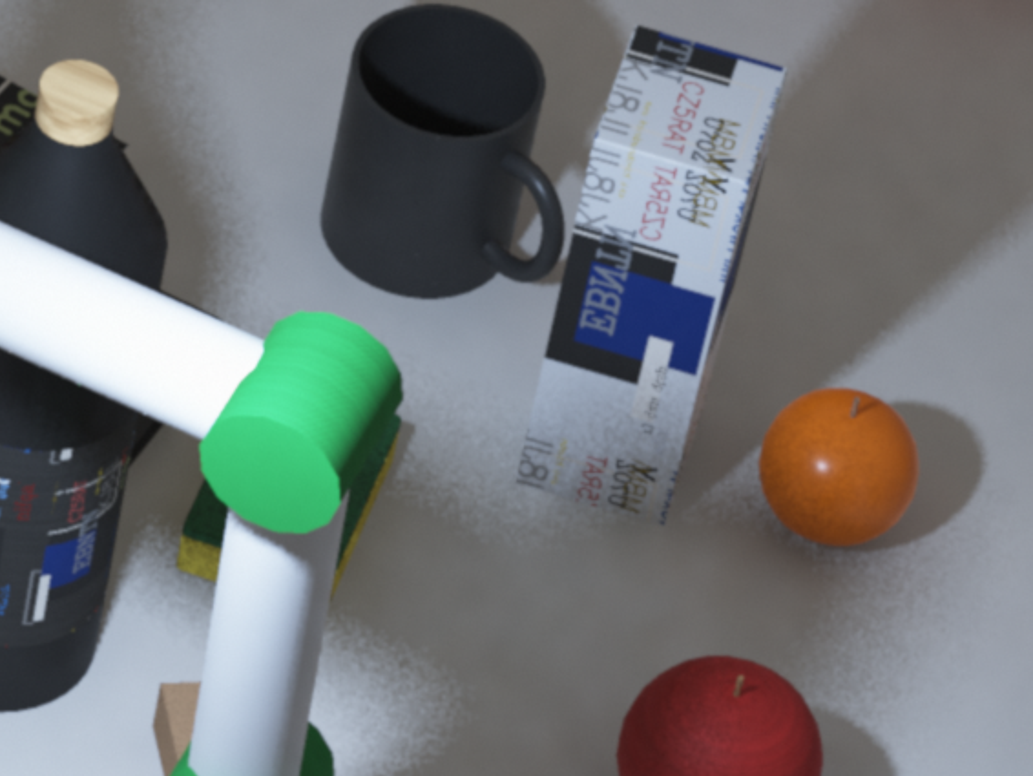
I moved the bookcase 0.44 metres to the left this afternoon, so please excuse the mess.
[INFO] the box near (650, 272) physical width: 0.07 metres
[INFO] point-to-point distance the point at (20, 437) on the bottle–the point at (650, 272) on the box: 0.3 metres
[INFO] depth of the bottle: 3.31 metres
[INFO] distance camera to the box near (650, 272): 3.46 metres
